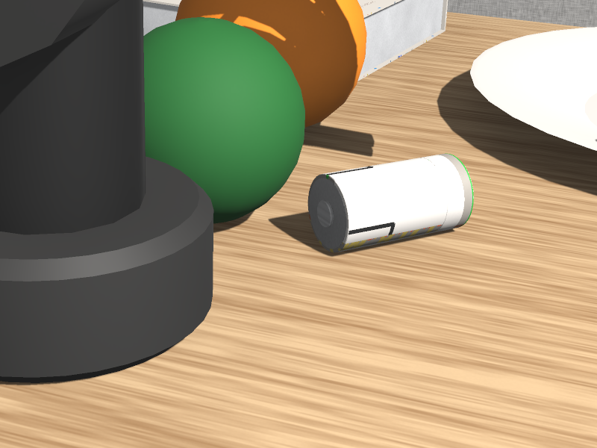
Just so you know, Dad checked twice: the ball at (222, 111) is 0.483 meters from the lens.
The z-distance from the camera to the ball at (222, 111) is 0.483 meters.
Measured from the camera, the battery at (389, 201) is 0.504 meters away.
